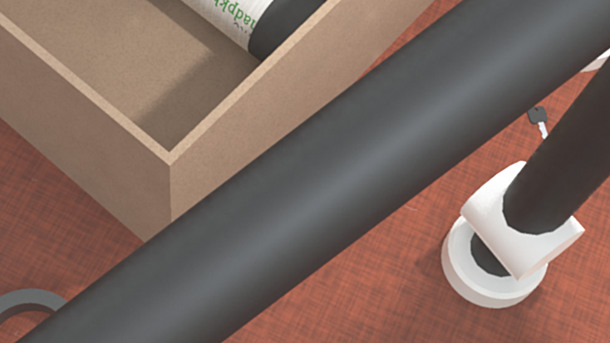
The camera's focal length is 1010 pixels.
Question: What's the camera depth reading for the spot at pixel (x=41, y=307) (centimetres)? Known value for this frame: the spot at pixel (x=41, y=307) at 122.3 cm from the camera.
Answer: 122.3 cm

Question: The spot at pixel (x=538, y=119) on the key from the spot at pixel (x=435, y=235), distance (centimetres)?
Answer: 23.5 cm

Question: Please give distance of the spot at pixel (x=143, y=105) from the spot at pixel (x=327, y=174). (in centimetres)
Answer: 85.8 cm

